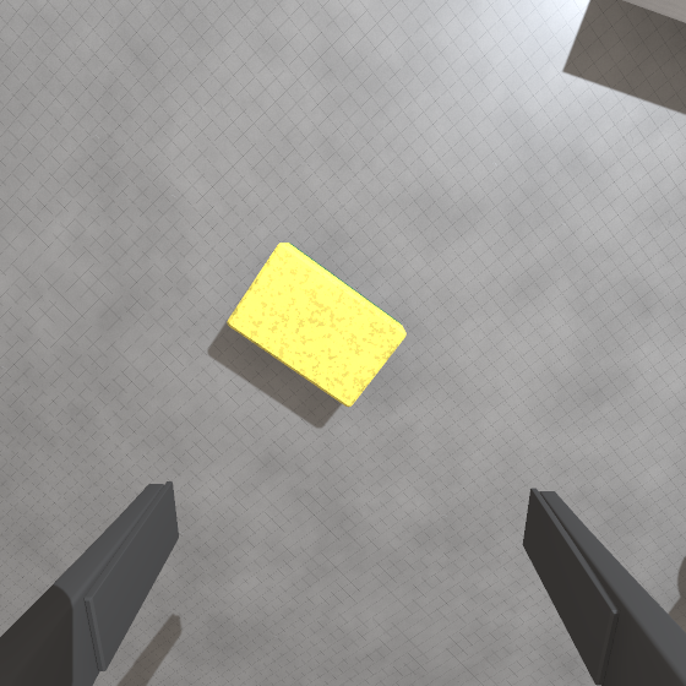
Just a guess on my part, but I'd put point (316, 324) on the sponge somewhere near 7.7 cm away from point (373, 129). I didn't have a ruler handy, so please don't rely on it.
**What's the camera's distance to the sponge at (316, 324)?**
Approx. 25.6 cm

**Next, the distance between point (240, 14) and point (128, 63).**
Approx. 7.1 cm

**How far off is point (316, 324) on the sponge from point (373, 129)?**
Approx. 12 cm

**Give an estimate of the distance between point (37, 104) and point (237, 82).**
Approx. 12 cm

